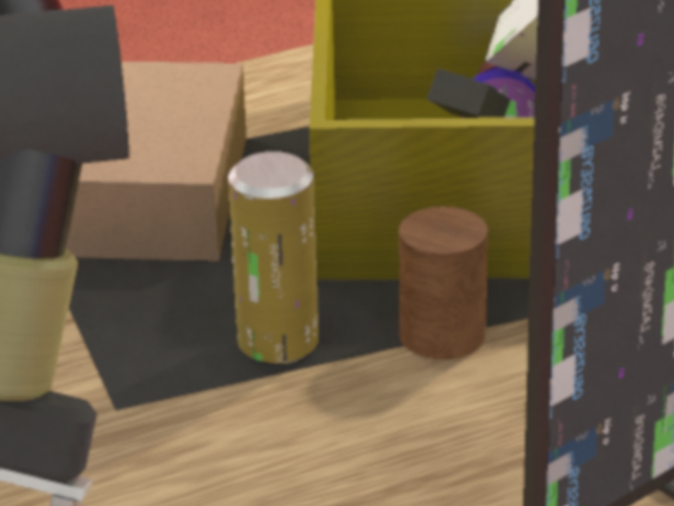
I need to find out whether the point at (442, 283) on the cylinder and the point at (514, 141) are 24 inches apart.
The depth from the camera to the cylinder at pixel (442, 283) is 57 inches.
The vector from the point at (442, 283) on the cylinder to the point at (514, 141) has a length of 5 inches.
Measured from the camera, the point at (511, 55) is 64 inches away.
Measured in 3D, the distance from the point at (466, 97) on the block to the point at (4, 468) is 25 inches.
